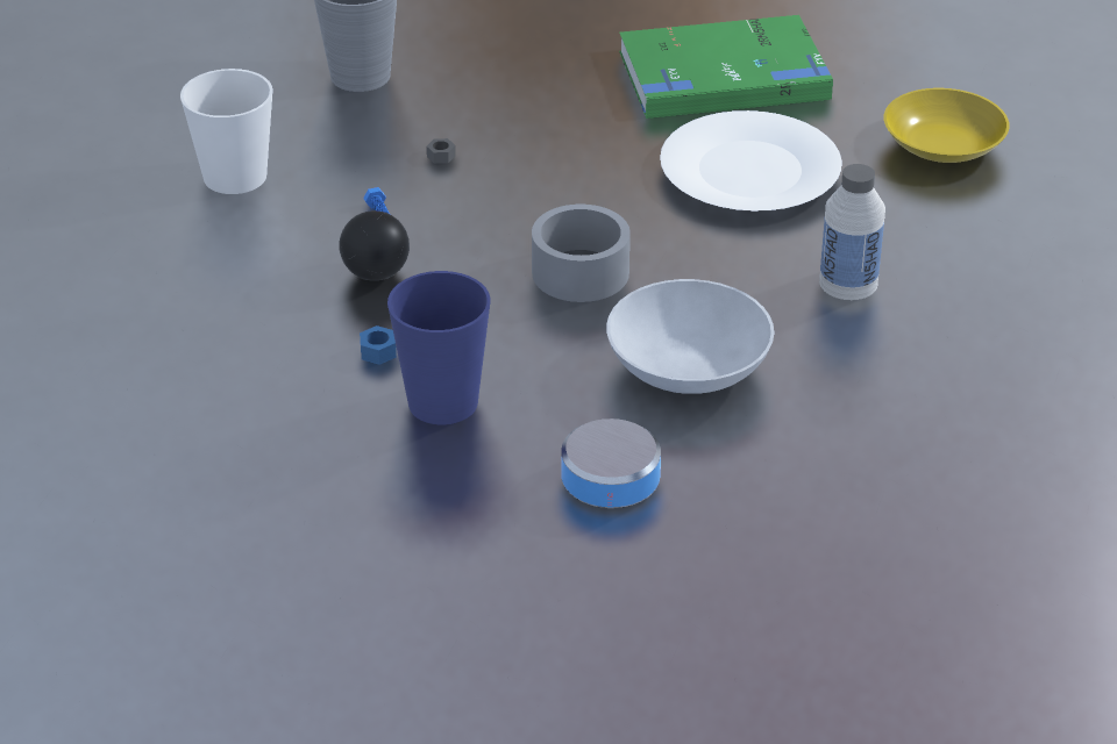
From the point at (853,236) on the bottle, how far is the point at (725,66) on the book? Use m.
0.4 metres
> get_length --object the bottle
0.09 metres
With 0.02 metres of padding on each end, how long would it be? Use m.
0.13 metres
